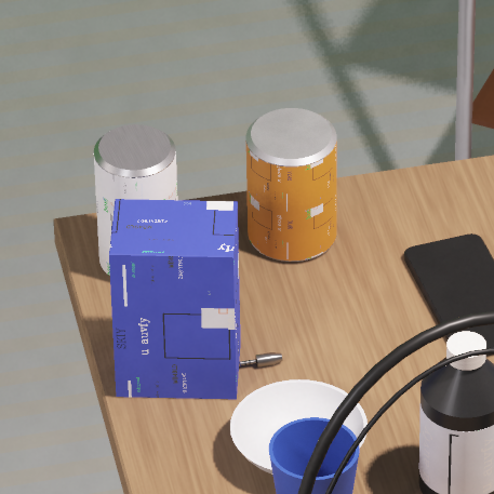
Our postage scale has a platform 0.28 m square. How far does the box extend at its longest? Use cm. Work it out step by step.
Depth ≈ 324.6 cm
Edge pixels: (175, 200), (175, 397)
Size in the image = 397 - 200 = 197 px
Focal length ≈ 4120 px
Actual size = depth × size in the image / focal length = 324.6 × 197 / 4120 = 15.5 cm
